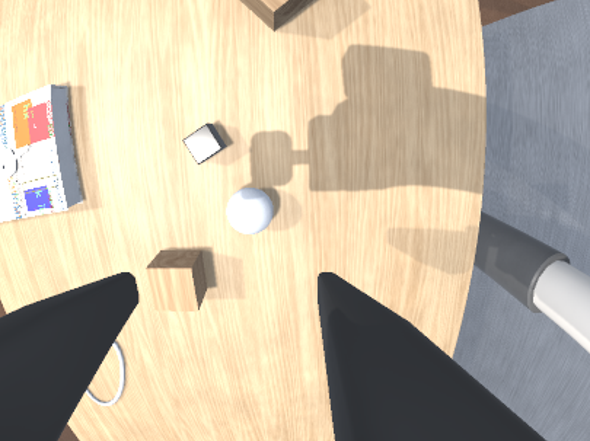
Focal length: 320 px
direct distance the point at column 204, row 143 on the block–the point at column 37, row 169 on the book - 17.6cm
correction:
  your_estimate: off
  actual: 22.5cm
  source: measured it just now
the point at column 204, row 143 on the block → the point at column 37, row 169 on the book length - 22.5cm
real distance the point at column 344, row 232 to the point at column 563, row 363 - 65.3cm
